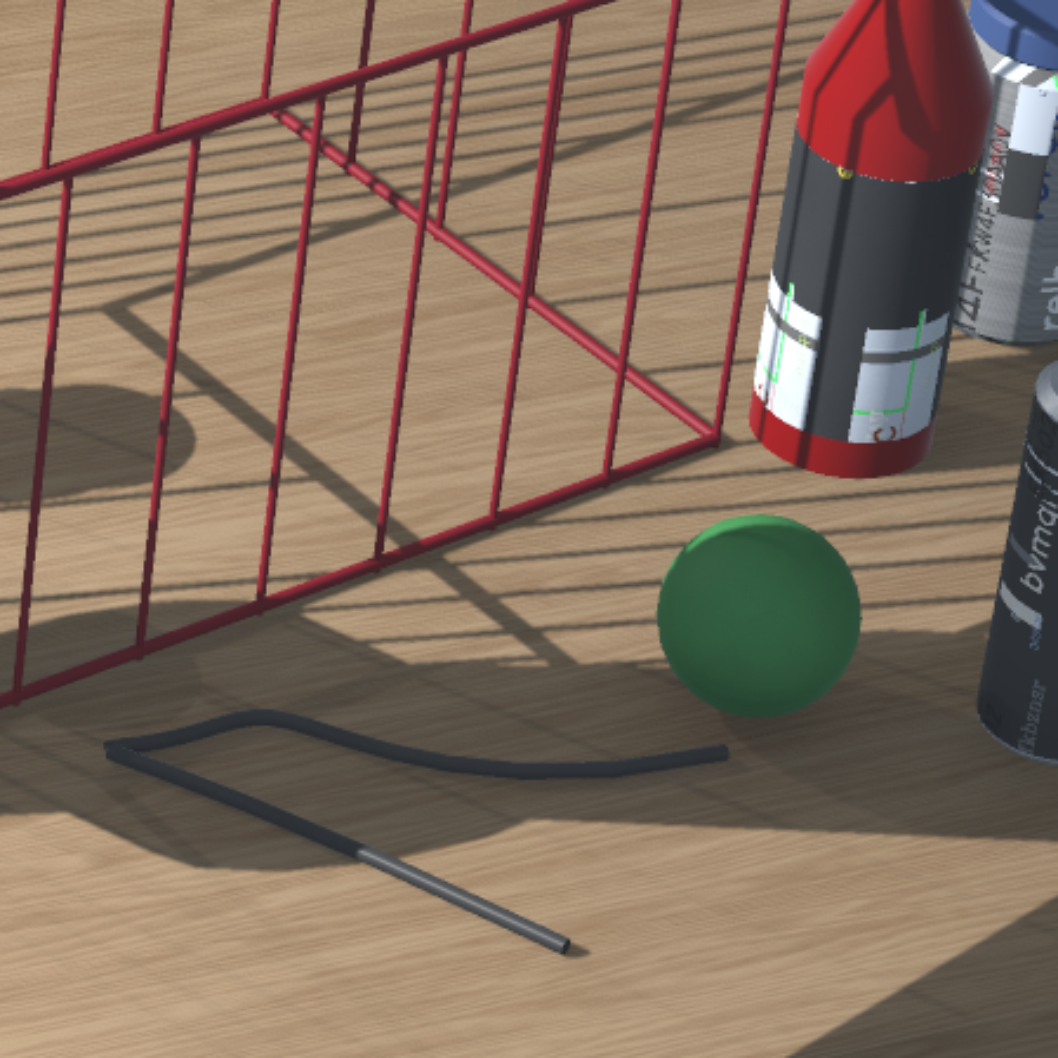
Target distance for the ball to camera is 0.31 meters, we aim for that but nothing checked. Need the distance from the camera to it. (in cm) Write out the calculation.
Physical span ~ 6.6 cm
Endpoints: (688, 688), (831, 544)
Span in pixels = sqrt((831 - 688)**2 + (688 - 544)**2) = 203 px
Focal length ~ 7730 px
Depth = focal length * physical span / span in pixels = 7730 * 6.6 / 203 = 251.3 cm
